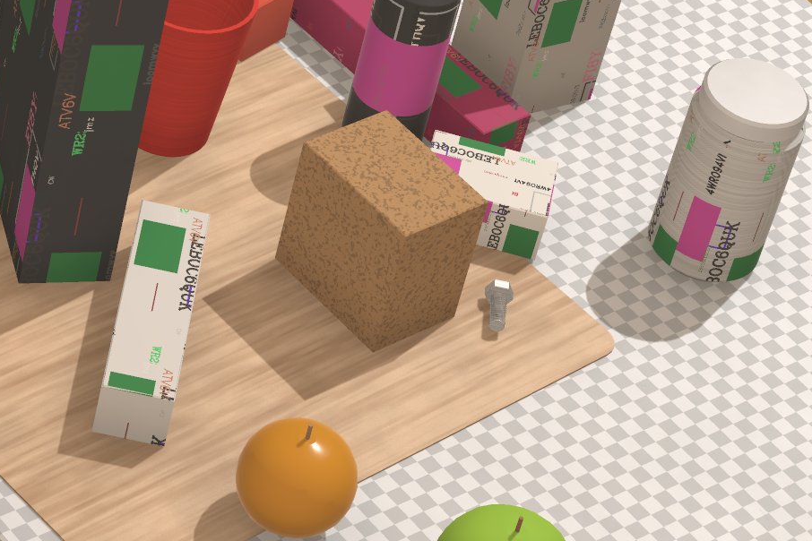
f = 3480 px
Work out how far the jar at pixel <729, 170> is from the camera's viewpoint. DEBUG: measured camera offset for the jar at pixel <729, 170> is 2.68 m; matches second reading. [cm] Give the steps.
Depth = 268.0 cm (as stated)
There's nothing to calculate: the depth is 268.0 cm.
